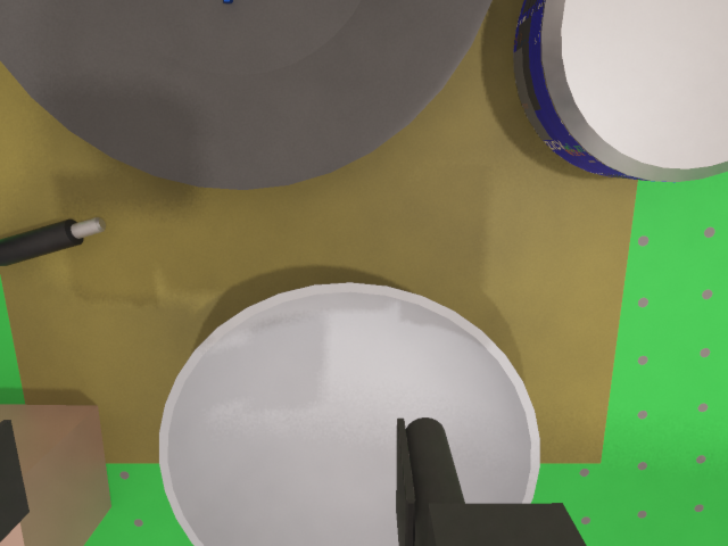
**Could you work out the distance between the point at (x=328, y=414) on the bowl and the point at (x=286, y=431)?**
0.7 inches.

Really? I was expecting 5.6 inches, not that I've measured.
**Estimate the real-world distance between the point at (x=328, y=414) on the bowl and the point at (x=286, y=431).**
0.7 inches.

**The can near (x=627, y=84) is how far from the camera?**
5.3 inches.

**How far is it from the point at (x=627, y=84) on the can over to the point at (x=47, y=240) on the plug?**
7.6 inches.

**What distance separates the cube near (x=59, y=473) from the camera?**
6.8 inches.

